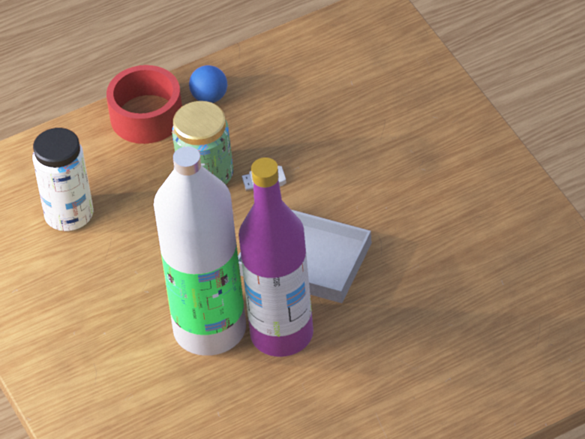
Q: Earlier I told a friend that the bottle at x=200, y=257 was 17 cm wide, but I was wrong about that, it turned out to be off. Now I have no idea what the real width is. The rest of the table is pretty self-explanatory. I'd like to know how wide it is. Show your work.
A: Depth ≈ 319.8 cm
Edges: (162, 256), (236, 245)
Span in the image = √((236 − 162)² + (256 − 245)²) = 75 px
Focal length ≈ 2770 px
Real span = depth × span in the image ÷ focal length = 319.8 × 75 ÷ 2770 = 8.7 cm
